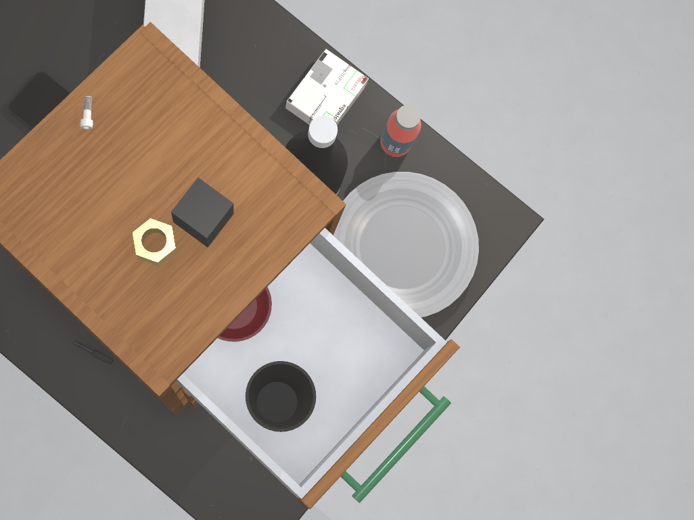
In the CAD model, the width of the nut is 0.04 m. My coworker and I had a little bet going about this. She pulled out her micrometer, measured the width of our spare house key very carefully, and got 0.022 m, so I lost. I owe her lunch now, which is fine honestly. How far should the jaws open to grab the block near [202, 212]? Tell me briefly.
0.05 m
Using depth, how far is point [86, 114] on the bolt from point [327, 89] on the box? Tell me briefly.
Straight line: 0.456 m.
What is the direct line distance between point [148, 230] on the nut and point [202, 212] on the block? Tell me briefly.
It comes to 0.062 m.
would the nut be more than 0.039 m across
yep
